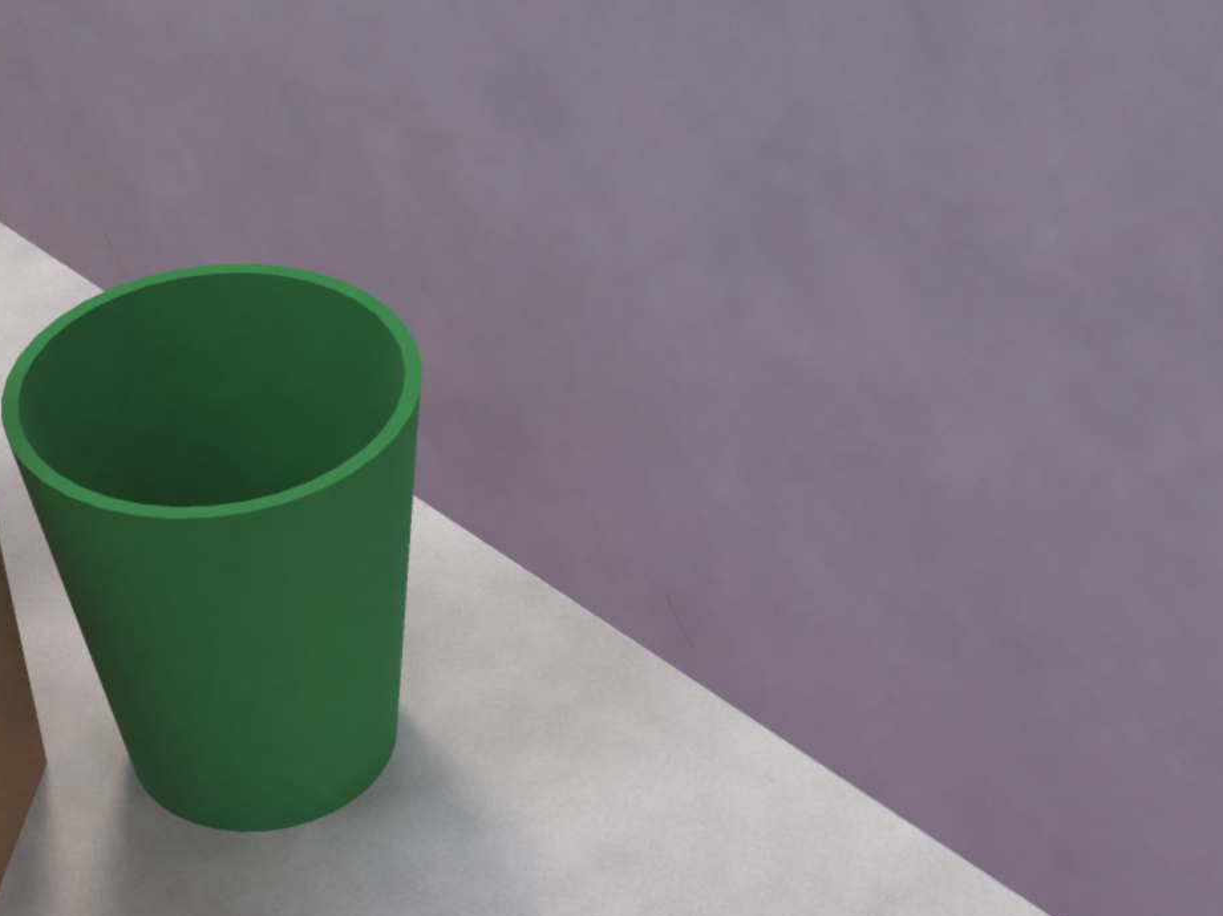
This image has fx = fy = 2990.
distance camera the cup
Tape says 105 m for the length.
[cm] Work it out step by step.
105 m can't be right, so I'll go by the picture.
Physical span: about 10.5 cm
Edges: (181, 817), (220, 264)
Apparent span = sqrt((220 - 181)^2 + (817 - 264)^2) = 554 px
Distance from the camera = focal length * physical span / apparent span = 2990 * 10.5 / 554 = 56.7 cm
